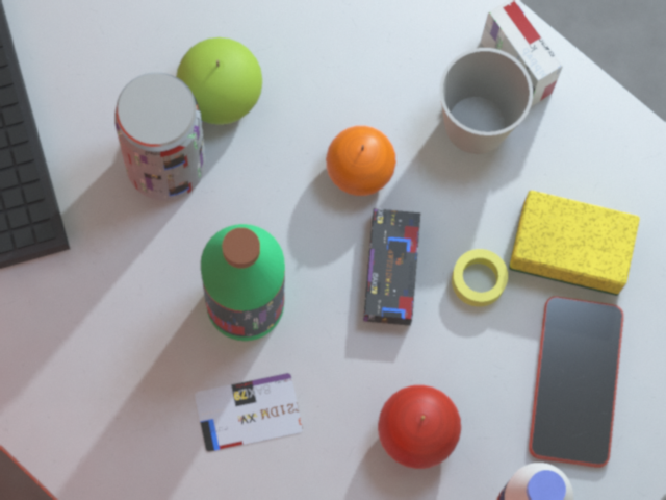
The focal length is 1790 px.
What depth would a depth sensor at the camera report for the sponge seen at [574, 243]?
~1.6 meters

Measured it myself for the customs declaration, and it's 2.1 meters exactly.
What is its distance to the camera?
2.1 meters

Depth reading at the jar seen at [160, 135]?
~2 meters

